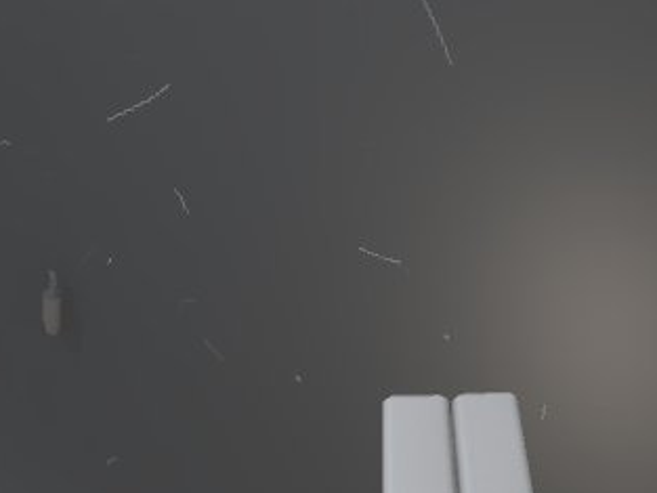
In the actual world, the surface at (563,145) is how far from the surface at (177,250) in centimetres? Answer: 15.1 centimetres
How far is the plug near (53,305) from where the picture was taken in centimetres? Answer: 24.9 centimetres
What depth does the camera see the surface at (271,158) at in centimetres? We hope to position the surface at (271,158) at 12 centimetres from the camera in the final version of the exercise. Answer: 20 centimetres
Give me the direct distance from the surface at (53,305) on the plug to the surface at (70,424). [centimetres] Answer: 9.5 centimetres
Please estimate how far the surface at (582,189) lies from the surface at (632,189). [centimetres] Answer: 1.8 centimetres
